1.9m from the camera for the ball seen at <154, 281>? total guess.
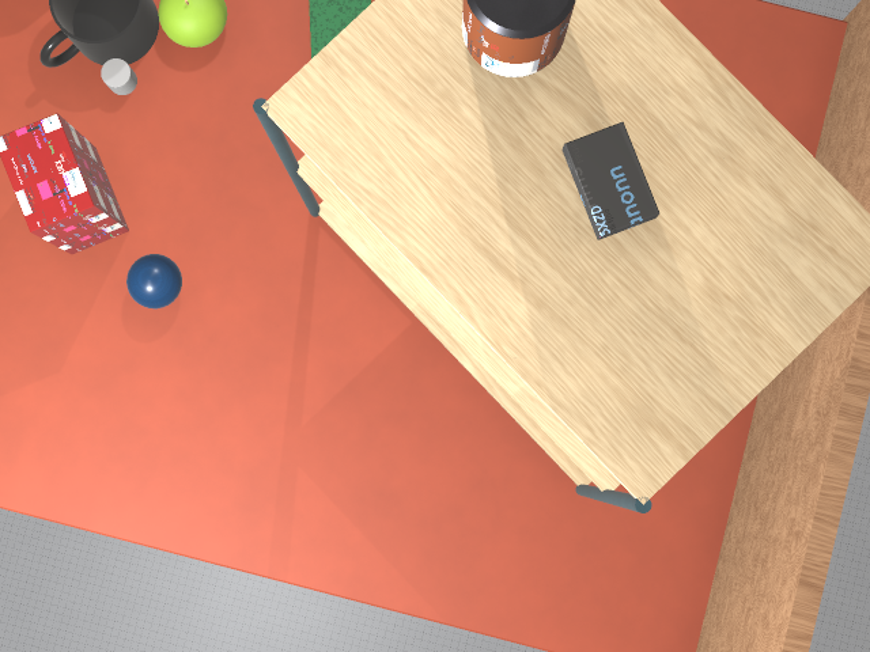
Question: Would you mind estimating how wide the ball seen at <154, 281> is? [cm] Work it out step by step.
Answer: Distance from the camera ≈ 151.9 cm
Endpoints: (127, 281), (181, 281)
Size in the image = 181 - 127 = 54 px
Focal length ≈ 1540 px
Real size = distance from the camera × size in the image / focal length = 151.9 × 54 / 1540 = 5.3 cm
